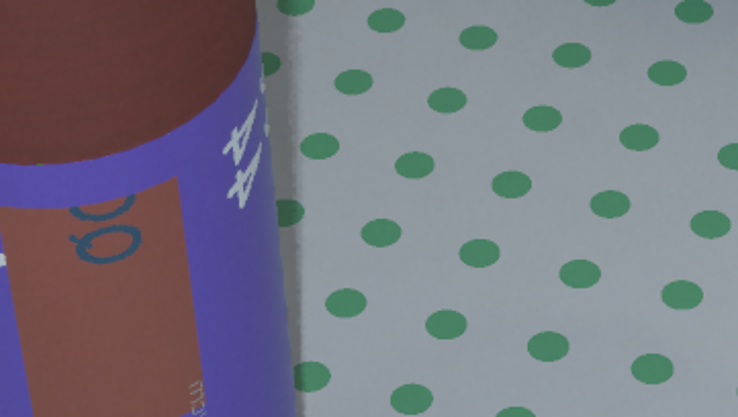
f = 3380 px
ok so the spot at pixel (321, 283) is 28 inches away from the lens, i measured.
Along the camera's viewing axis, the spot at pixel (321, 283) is 28 inches out.
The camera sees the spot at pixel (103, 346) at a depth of 23 inches.
